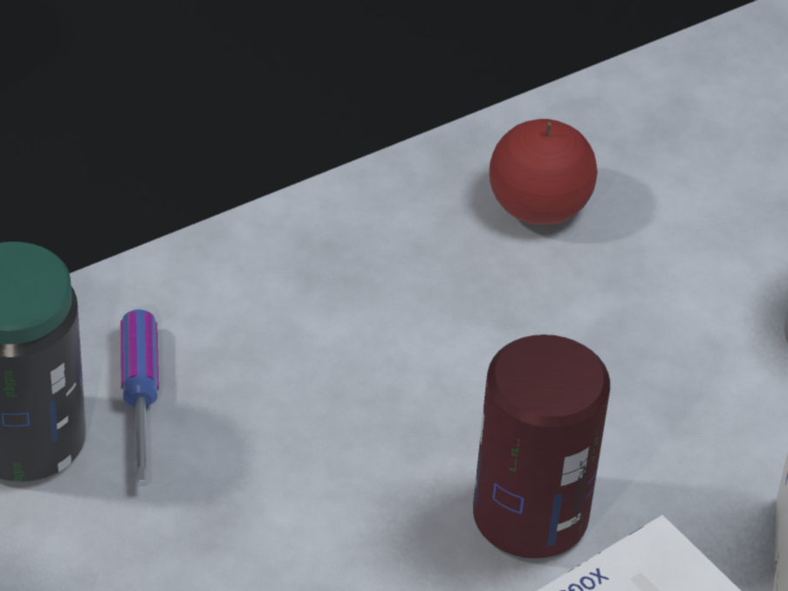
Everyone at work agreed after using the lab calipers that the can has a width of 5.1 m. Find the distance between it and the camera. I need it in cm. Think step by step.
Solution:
5.1 m can't be right, so I'll go by the picture.
Physical size: about 6.5 cm
Edges: (480, 439), (600, 453)
Size in pixels = sqrt((600 - 480)^2 + (453 - 439)^2) = 121 px
Focal length: about 2650 px
Depth = focal length * physical size / size in pixels = 2650 * 6.5 / 121 = 142.4 cm
